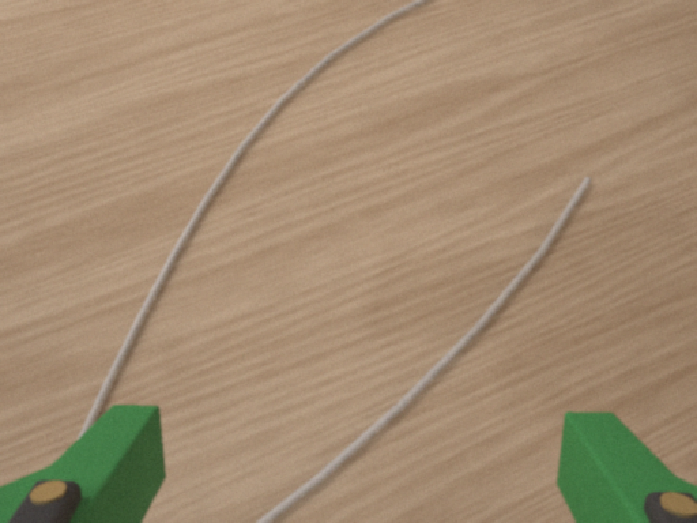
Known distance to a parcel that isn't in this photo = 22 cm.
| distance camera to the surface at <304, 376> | 21.3 cm. |
